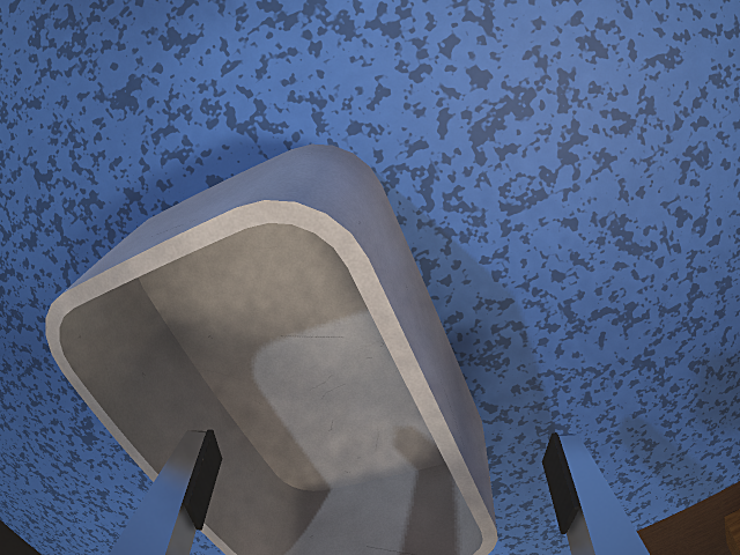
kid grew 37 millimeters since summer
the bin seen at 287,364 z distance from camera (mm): 203
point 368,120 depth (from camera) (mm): 159
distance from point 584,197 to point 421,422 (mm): 116
